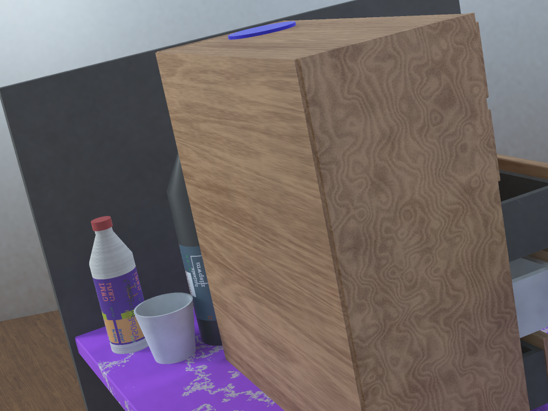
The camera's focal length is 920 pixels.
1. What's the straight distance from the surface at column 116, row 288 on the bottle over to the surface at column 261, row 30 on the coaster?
18.1 in
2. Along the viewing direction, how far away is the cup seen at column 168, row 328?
50.9 in
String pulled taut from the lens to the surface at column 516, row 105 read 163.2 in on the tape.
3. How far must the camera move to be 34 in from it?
129.2 in
